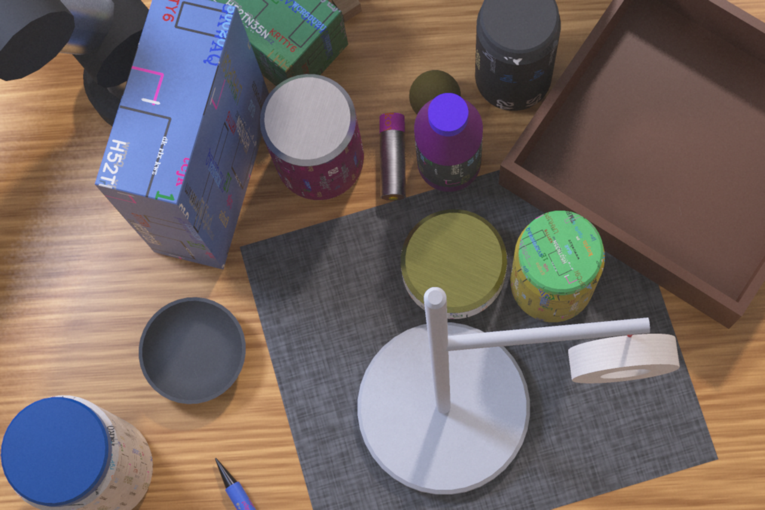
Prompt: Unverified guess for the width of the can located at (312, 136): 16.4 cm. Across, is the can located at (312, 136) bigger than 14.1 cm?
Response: no

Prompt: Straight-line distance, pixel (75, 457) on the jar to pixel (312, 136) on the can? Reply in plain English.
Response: Around 29.8 cm, point to point.

